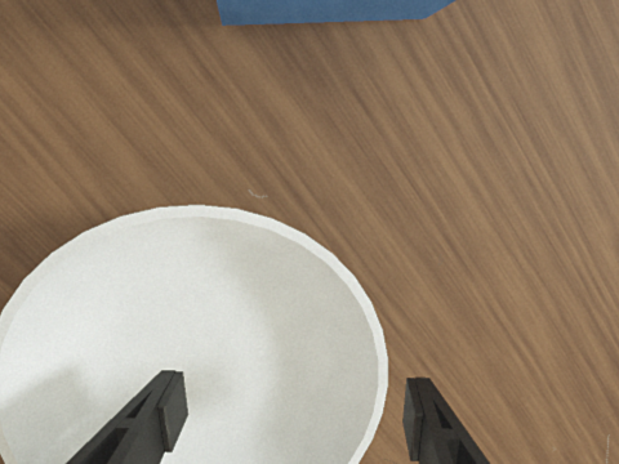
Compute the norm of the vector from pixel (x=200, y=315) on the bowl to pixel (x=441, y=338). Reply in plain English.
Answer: Estimated: 9 cm.
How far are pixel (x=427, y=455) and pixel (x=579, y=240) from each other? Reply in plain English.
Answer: Somewhere around 11 cm.
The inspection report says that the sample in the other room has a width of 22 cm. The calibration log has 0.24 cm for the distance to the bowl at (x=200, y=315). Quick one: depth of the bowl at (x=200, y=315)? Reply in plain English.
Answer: Roughly 14.3 cm. The 0.24 cm figure must have the wrong number or unit.
